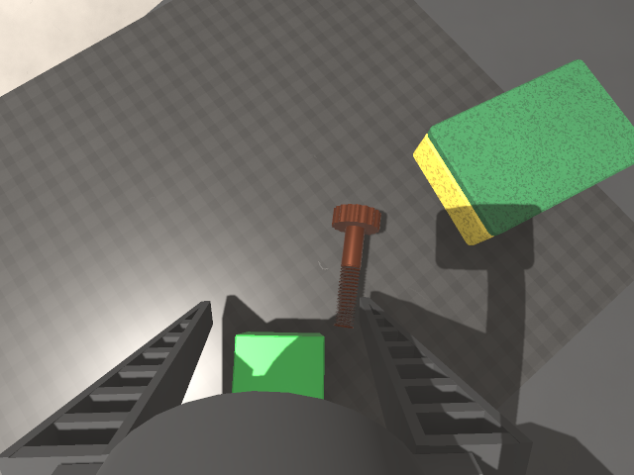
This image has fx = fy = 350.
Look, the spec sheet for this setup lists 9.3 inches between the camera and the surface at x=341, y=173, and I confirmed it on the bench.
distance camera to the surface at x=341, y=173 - 9.3 inches.
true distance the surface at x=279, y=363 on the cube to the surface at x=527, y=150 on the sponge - 7.2 inches.
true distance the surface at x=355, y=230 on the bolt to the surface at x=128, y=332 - 5.9 inches.
